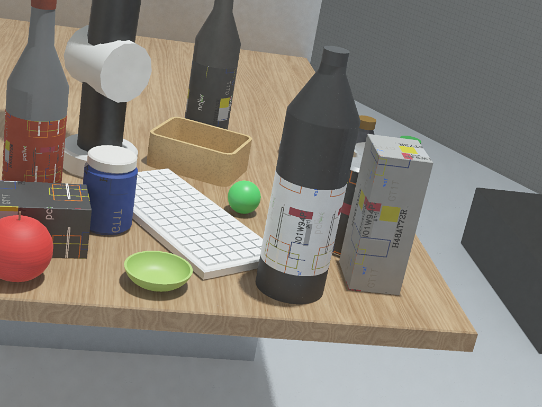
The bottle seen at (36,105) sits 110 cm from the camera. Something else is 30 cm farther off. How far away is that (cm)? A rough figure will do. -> 140 cm
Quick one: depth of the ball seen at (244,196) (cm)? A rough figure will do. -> 130 cm
